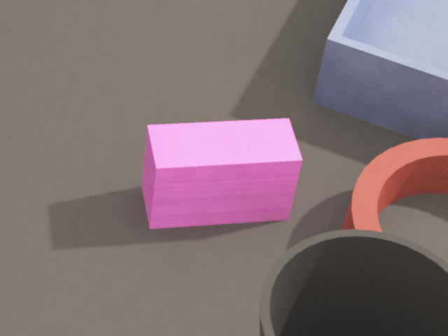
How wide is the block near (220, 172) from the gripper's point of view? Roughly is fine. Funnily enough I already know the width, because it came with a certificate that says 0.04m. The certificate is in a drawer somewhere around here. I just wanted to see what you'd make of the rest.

0.04m.

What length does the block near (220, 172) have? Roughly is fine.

0.06m.

